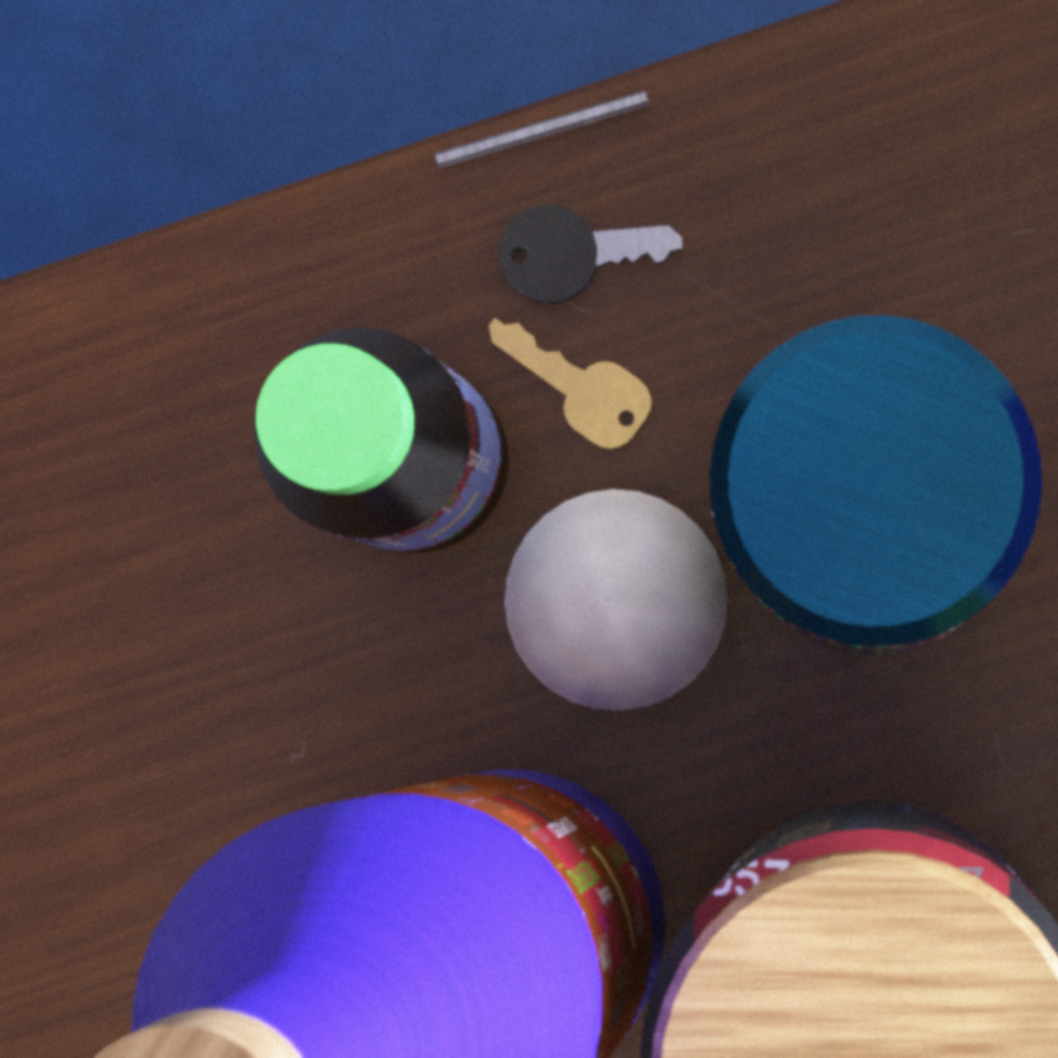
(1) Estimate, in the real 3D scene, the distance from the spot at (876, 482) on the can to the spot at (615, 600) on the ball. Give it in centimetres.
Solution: 9.4
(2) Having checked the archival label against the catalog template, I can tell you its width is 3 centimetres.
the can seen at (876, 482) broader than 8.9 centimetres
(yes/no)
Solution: no
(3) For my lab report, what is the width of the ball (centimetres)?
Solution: 5
